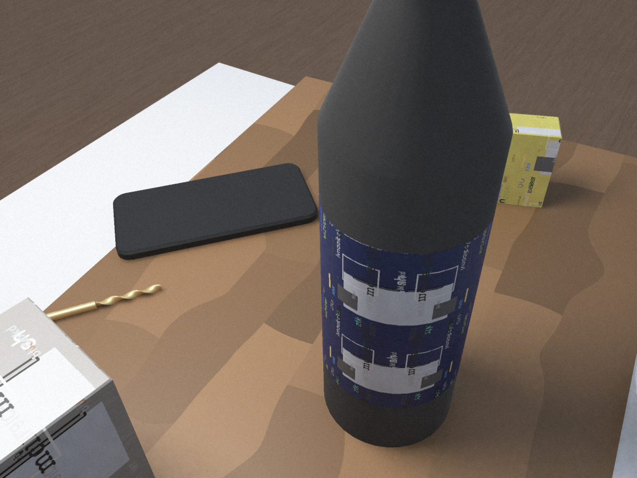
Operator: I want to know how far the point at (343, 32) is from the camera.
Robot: Close to 2.455 m.
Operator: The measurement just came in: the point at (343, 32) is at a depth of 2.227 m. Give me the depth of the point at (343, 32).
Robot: Depth: 2.227 m.
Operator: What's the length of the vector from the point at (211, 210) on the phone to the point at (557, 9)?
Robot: 2.309 m
